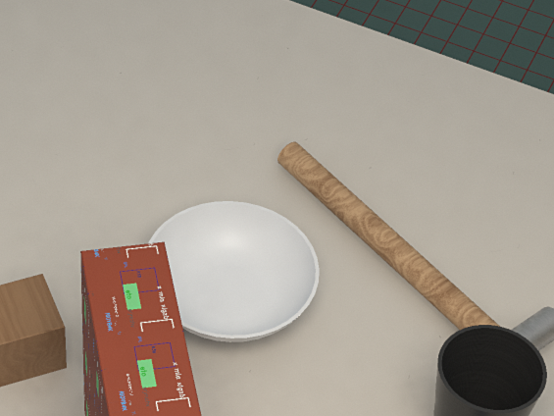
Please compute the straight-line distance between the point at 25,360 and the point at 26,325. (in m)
0.03 m

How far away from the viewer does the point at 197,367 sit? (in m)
1.33 m

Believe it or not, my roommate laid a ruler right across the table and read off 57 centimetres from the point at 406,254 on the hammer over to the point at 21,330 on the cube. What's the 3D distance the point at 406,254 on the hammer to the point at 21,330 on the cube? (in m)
0.57 m

